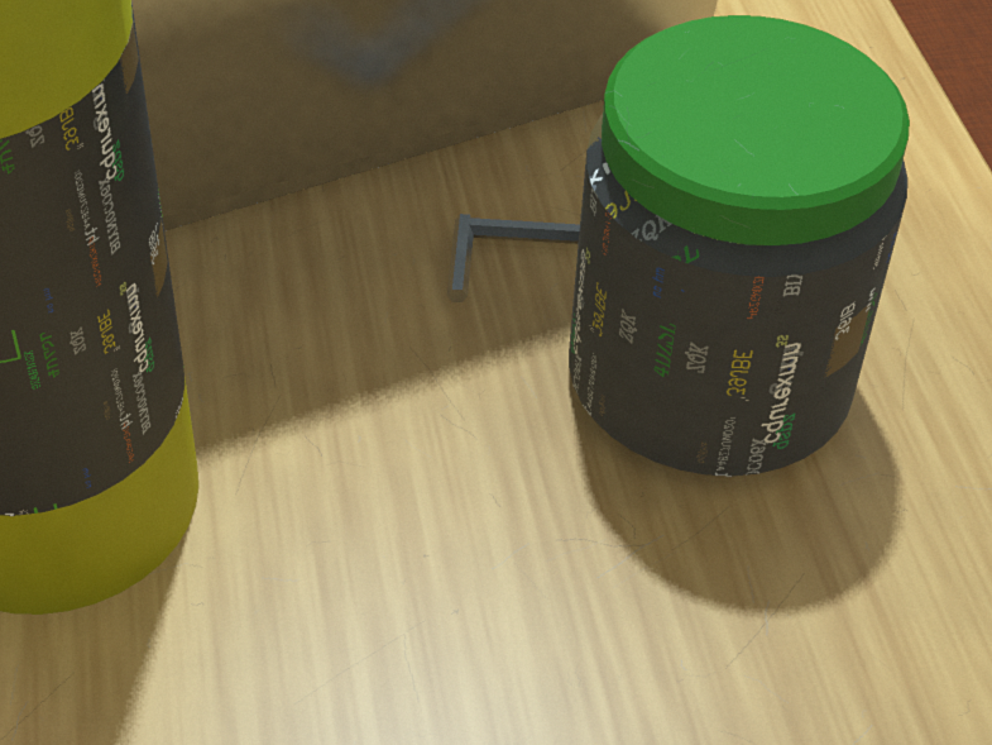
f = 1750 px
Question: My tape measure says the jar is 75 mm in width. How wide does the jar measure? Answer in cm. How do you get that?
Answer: Real size: about 7.5 cm (as stated)
Answer: 7.5 cm
